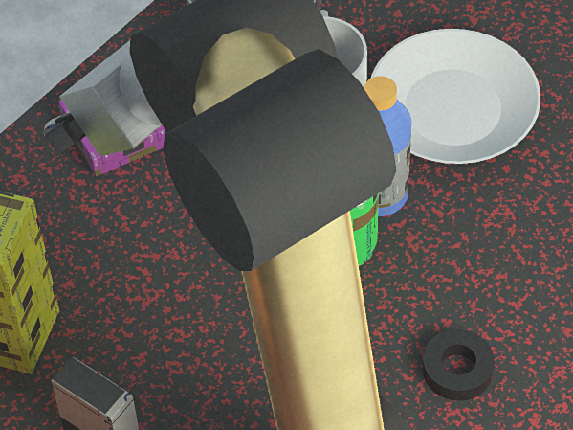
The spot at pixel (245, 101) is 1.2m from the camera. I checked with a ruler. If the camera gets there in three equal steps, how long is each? 0.4m
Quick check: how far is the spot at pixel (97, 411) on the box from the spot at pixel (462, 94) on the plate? 0.53m
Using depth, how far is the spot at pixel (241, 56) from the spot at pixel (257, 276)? 0.15m
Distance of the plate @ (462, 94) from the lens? 1.87m
